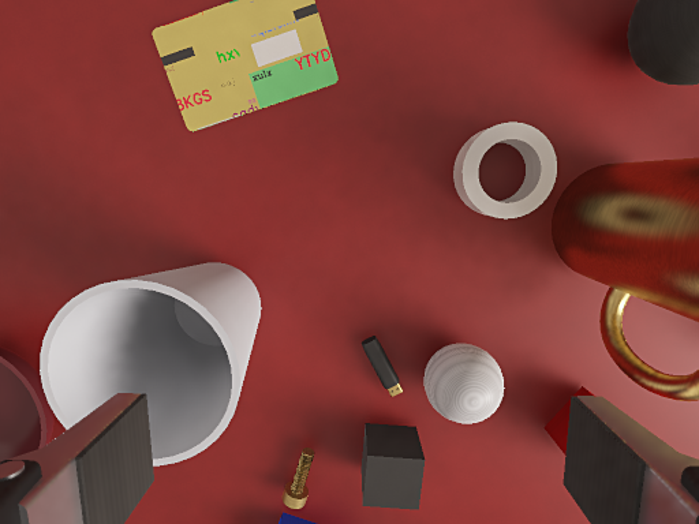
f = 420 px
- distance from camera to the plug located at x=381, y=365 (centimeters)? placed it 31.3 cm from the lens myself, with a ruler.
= 31.3
